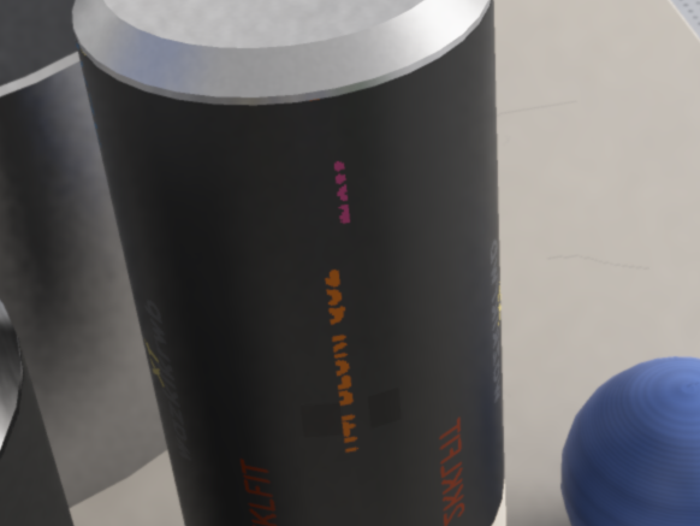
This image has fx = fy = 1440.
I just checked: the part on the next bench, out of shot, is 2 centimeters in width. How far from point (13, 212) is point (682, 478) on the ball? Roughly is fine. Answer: 12 centimeters
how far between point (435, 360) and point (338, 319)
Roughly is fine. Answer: 2 centimeters
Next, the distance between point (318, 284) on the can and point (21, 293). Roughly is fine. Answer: 10 centimeters
